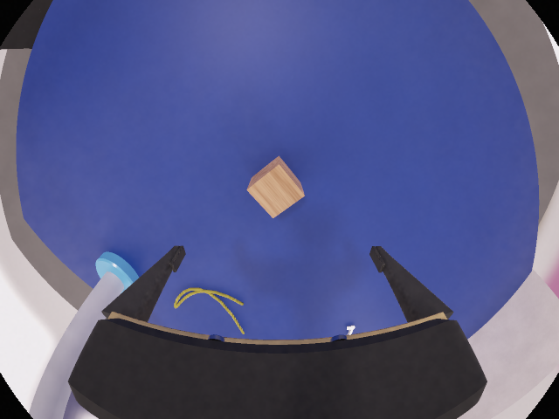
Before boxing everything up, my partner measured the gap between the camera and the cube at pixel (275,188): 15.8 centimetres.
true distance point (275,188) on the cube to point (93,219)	27.8 centimetres.
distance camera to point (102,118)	15 centimetres.
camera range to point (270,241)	22.1 centimetres.
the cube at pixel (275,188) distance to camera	15.8 centimetres.
